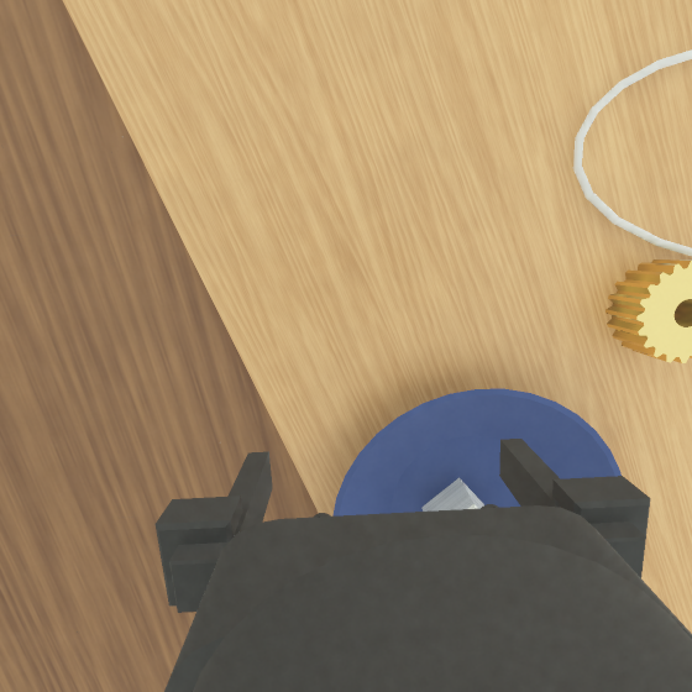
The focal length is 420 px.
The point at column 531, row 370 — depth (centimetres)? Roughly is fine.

Roughly 22 cm.

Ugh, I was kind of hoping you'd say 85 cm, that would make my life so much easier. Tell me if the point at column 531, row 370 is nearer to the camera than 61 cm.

Yes.

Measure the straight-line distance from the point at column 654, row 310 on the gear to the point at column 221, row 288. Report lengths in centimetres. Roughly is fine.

Roughly 20 cm.

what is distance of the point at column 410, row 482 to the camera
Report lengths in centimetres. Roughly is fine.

Roughly 23 cm.

